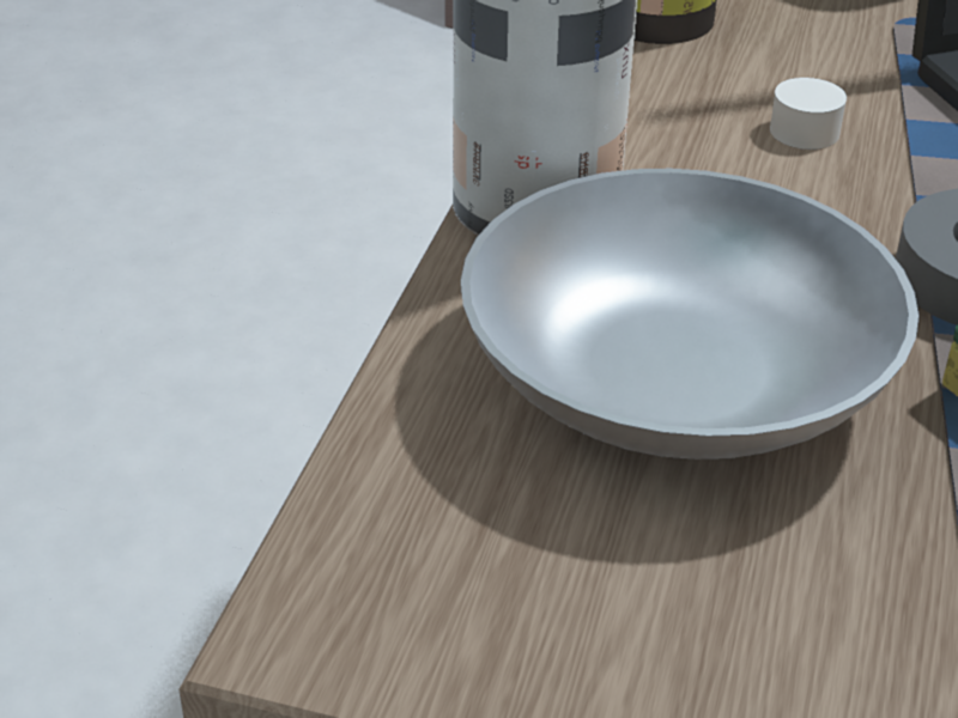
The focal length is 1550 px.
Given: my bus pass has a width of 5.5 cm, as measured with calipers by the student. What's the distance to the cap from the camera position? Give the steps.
Physical size: about 2.9 cm
Endpoints: (773, 107), (842, 119)
Size in the image = sqrt((842 - 773)^2 + (119 - 107)^2) = 70 px
Distance from the camera = focal length * physical size / size in the image = 1550 * 2.9 / 70 = 64.2 cm
